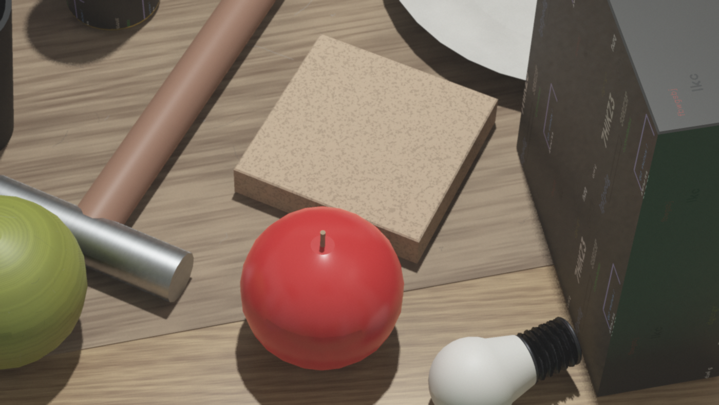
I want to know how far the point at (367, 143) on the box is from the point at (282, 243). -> It's about 118 millimetres.
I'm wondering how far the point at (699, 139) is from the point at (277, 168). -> ~279 millimetres
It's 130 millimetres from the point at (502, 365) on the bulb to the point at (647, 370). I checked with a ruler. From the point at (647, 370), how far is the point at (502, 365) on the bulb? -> That's given as 130 millimetres.
